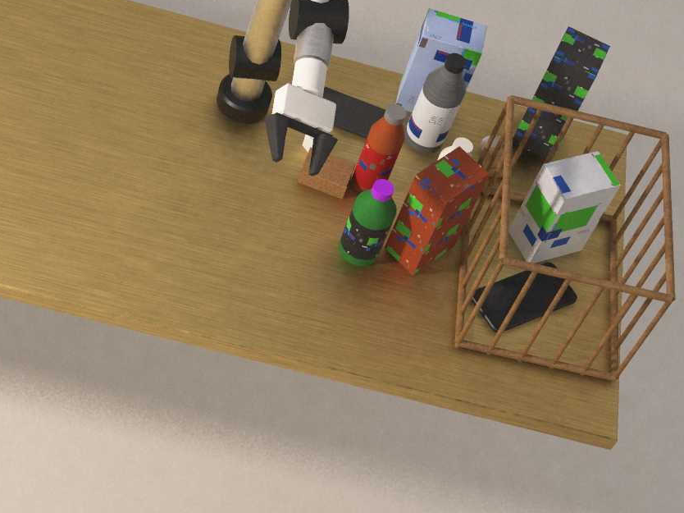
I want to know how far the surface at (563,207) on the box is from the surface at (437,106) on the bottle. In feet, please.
0.8 ft
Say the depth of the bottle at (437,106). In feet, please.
7.7 ft
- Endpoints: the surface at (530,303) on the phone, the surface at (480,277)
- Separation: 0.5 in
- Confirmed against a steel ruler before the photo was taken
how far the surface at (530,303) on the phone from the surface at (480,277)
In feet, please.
That 0.5 in doesn't fit this picture. I'd estimate 0.5 ft.
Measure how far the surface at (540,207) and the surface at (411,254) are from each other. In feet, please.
0.7 ft
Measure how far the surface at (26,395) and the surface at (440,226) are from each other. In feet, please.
3.6 ft
